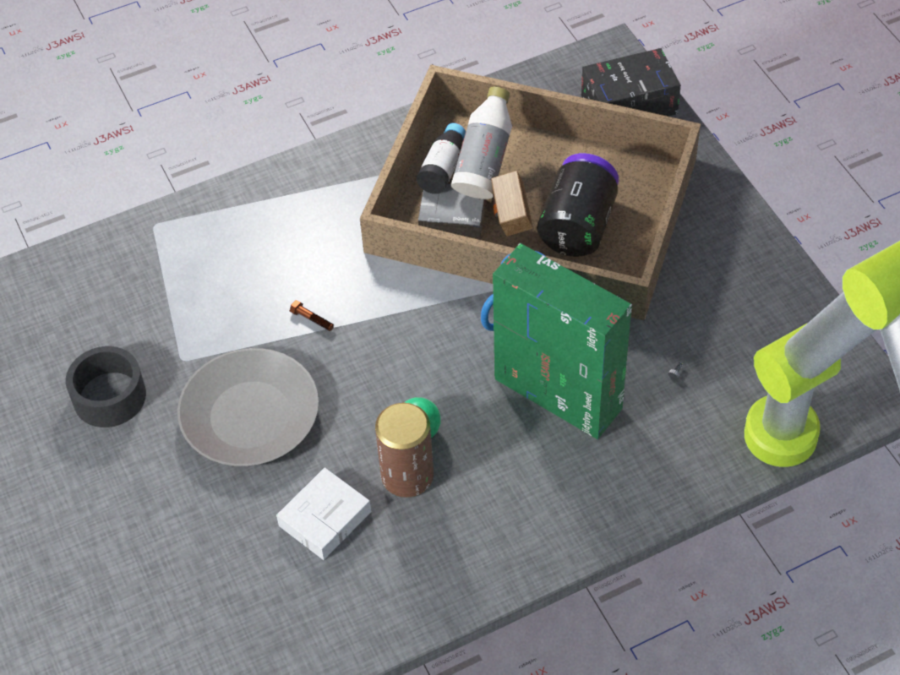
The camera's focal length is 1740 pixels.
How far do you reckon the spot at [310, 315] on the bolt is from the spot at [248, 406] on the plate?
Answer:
0.5 ft
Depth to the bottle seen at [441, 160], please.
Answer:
7.9 ft
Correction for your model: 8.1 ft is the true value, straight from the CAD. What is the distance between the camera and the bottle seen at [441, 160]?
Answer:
8.1 ft
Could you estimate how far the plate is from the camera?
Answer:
7.6 ft
